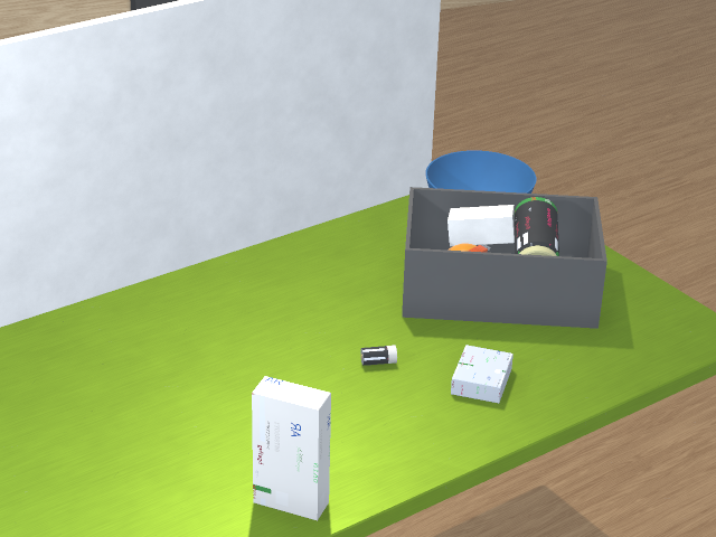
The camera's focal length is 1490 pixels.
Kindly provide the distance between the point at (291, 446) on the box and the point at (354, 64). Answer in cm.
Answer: around 99 cm
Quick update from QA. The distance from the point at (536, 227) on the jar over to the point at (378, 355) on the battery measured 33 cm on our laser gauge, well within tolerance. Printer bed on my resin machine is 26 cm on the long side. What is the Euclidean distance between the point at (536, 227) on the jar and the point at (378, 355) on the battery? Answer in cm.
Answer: 33 cm
